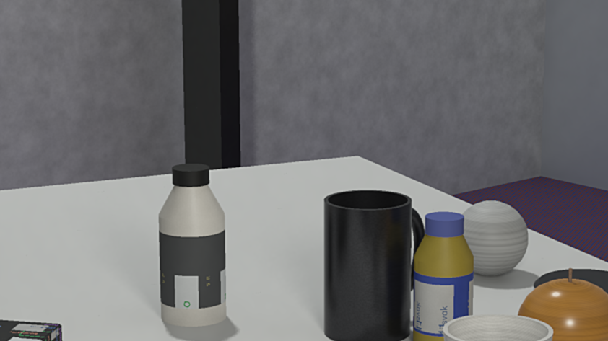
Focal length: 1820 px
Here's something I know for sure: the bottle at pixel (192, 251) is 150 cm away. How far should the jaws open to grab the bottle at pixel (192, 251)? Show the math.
Depth ≈ 150.0 cm (given)
Edge pixels: (159, 245), (224, 244)
Apparent size = √((224 - 159)² + (245 - 244)²) = 65 px
Real size = depth · apparent size / focal length = 150.0 · 65 / 1820 = 5.4 cm
